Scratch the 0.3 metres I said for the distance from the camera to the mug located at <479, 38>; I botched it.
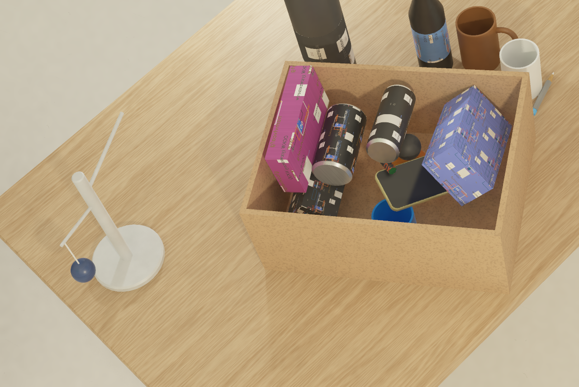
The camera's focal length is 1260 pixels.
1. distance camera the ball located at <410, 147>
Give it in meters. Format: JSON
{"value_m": 2}
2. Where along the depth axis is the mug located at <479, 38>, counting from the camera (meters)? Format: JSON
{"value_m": 2.1}
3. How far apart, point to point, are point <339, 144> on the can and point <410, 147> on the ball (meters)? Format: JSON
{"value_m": 0.1}
